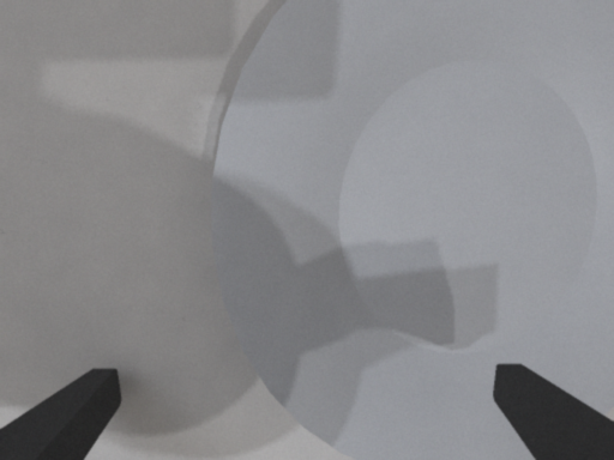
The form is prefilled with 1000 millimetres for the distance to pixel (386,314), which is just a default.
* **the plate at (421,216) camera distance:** 122 millimetres.
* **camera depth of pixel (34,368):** 105 millimetres.
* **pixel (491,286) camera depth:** 131 millimetres.
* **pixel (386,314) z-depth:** 123 millimetres.
